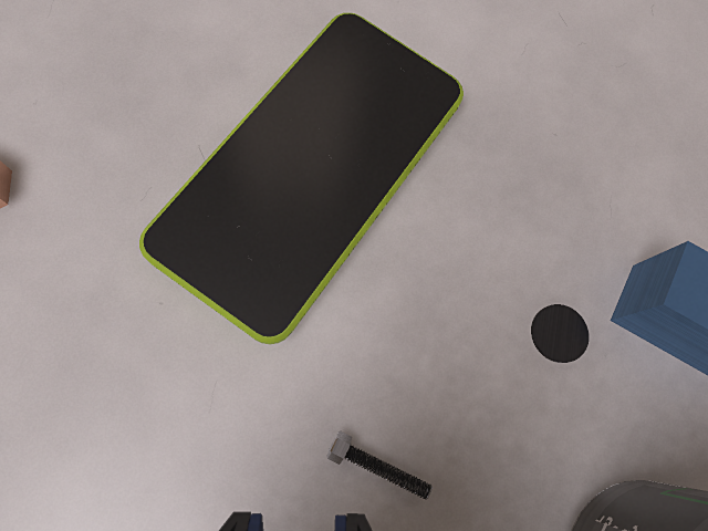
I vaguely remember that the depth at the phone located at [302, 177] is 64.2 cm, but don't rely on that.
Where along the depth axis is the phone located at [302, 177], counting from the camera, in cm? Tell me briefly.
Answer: Looks like 21.9 cm.
